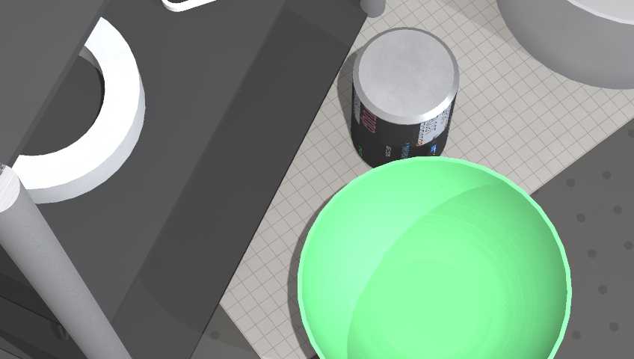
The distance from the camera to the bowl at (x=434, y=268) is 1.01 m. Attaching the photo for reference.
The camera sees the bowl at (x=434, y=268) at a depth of 1.01 m.
